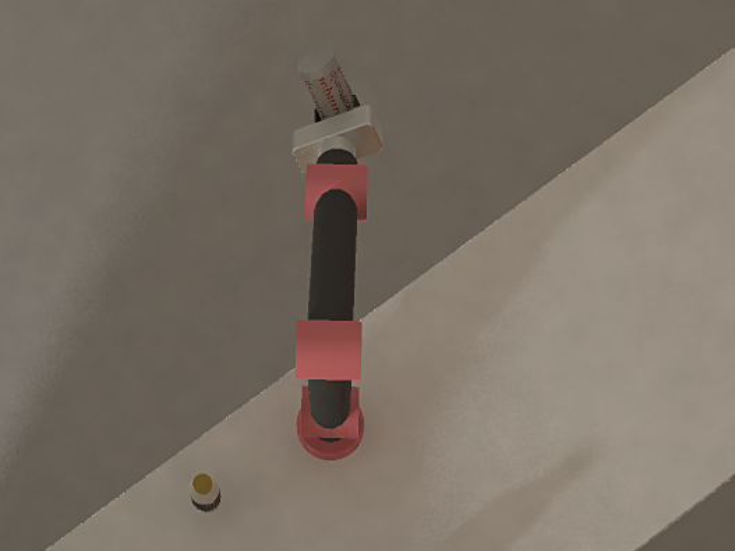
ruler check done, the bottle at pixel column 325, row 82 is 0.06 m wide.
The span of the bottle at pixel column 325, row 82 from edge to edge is 0.06 m.
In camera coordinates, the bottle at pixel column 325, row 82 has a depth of 3.52 m.
